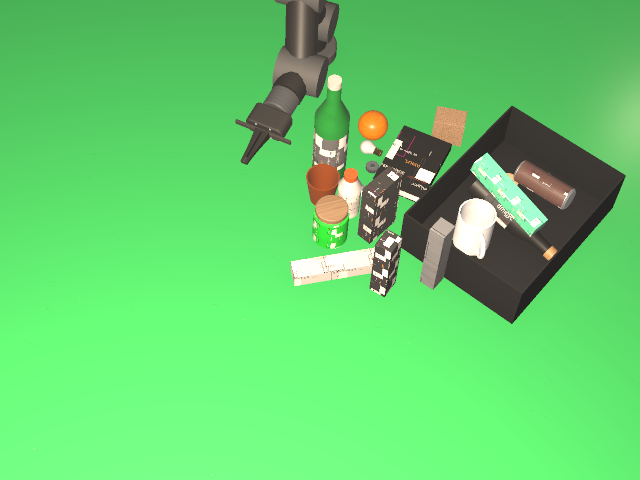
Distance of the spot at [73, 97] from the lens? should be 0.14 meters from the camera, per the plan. Seen from the camera, the spot at [73, 97] lies at a depth of 2.79 meters.
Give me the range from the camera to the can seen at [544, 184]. In camera coordinates, the can seen at [544, 184] has a depth of 2.6 meters.
